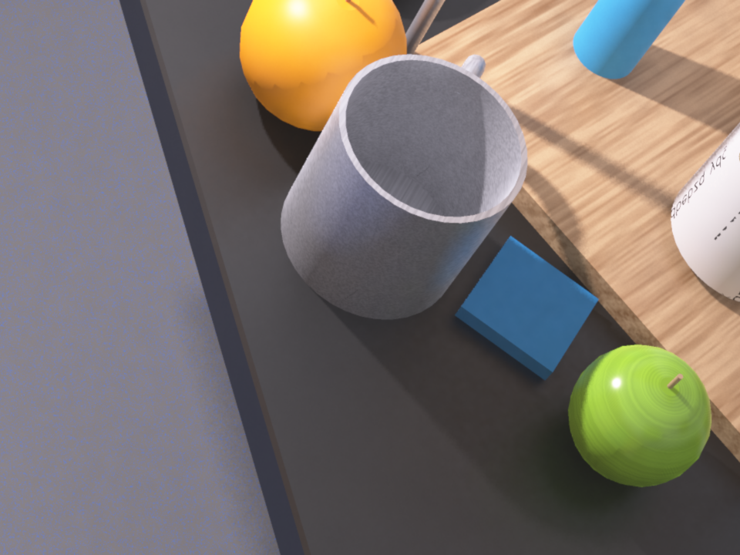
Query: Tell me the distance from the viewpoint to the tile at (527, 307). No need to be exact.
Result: Approximately 85 centimeters.
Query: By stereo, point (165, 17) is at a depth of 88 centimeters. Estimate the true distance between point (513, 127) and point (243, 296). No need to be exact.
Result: Approximately 14 centimeters.
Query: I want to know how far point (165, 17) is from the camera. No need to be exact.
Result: 88 centimeters.
